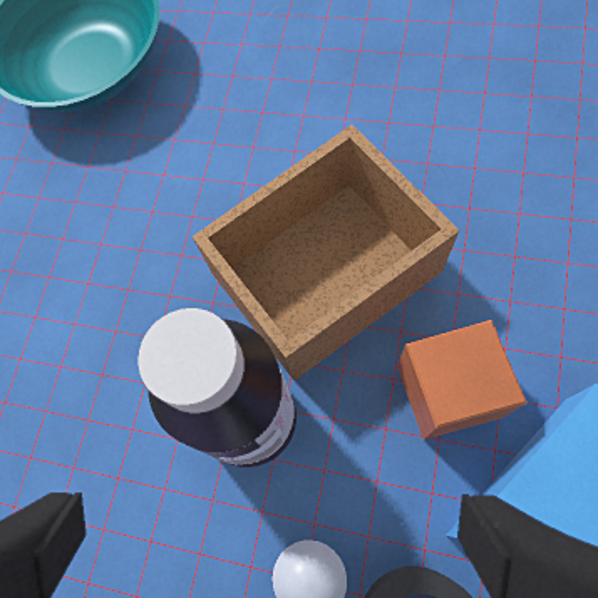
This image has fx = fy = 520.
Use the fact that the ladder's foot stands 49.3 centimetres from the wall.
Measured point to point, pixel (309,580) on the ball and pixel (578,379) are 15.3 centimetres apart.
